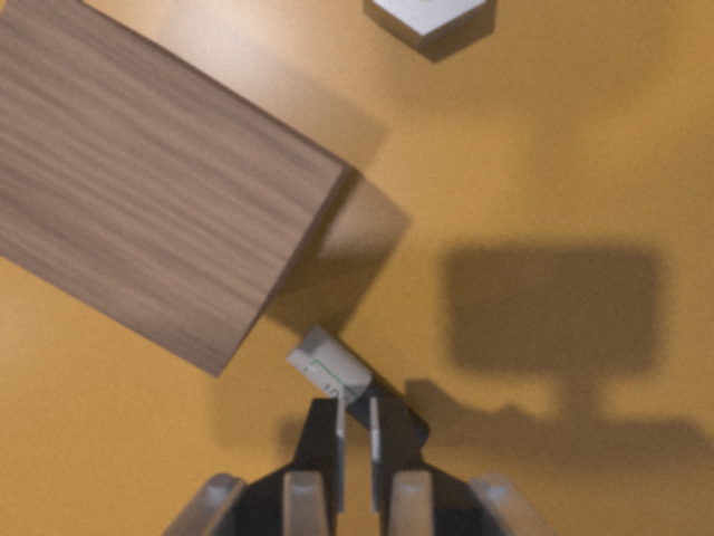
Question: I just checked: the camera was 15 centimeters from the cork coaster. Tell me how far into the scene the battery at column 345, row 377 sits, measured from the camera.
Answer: 15.2 centimeters

